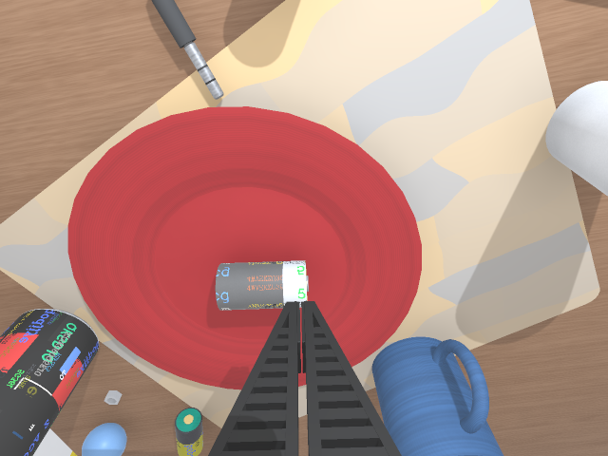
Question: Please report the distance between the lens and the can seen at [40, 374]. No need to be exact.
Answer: about 23 centimetres

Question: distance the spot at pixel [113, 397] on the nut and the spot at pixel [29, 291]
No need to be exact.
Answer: about 13 centimetres

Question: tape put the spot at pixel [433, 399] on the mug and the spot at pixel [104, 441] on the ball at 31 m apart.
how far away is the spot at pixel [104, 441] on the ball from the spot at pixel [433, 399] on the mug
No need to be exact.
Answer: 31 m can't be right. It looks like about 31 centimetres.

